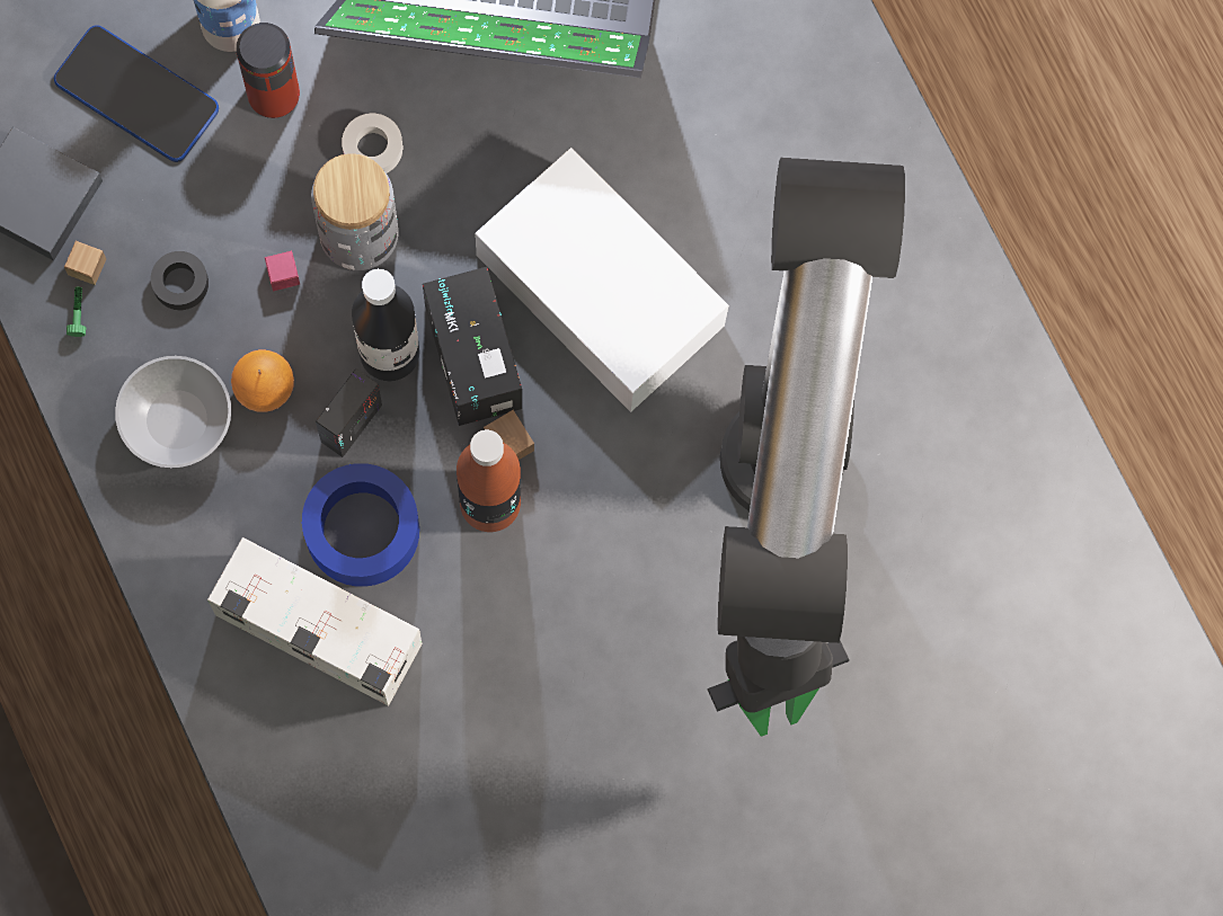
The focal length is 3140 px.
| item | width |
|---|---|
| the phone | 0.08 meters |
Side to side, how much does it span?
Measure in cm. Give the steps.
Physical size ≈ 8.0 cm (as stated)
There's nothing to calculate: the width is 8.0 cm.
